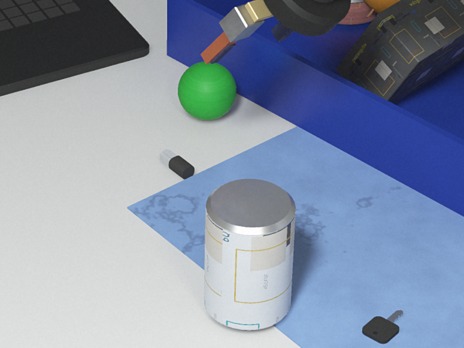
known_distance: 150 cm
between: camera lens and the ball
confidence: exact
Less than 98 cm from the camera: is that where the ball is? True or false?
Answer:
False
